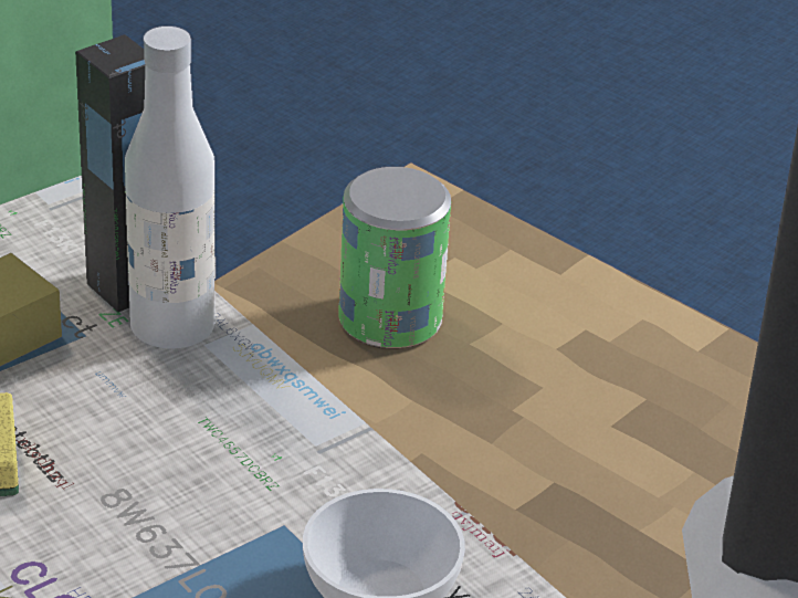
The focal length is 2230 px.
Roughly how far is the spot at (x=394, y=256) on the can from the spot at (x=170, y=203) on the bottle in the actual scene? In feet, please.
0.5 feet

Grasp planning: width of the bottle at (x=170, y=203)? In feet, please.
0.2 feet

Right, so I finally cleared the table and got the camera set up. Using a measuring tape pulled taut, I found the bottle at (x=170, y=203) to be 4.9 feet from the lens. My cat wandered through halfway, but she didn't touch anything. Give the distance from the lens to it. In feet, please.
4.9 feet

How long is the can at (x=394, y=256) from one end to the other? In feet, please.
0.4 feet

